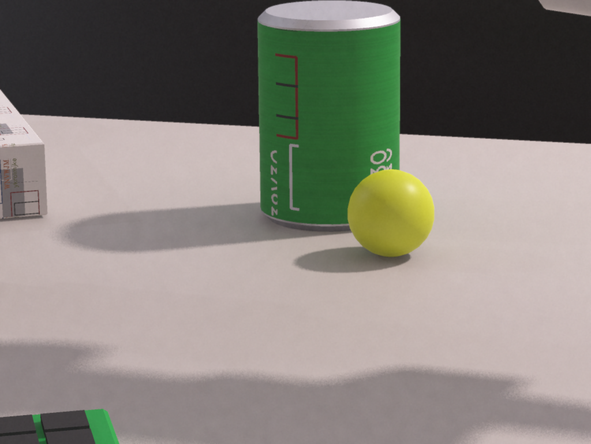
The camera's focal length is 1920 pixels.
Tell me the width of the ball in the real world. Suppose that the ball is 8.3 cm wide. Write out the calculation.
Physical size = 8.3 cm, as given
No estimate is needed, so the answer is 8.3 cm.
